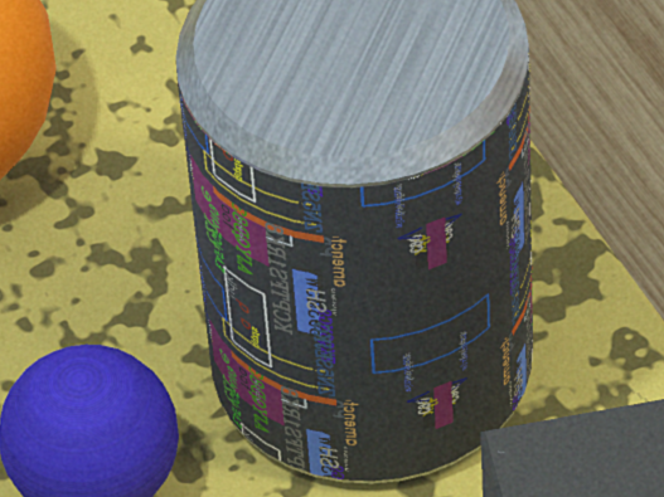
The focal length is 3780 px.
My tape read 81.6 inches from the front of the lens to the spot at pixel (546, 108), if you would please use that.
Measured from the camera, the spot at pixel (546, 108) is 81.6 inches away.
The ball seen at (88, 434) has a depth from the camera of 37.1 inches.
